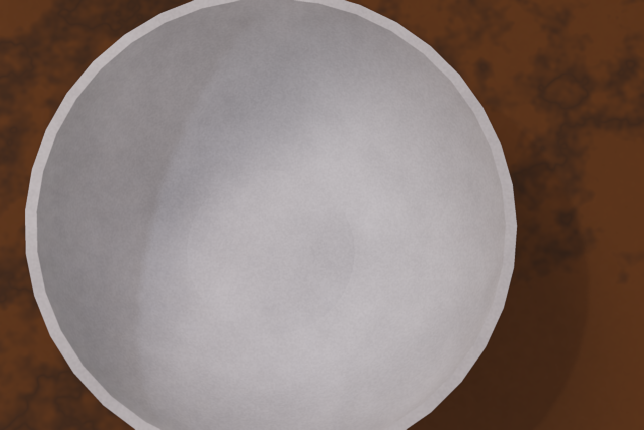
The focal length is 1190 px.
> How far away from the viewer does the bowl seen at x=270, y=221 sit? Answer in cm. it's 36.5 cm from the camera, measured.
36.5 cm
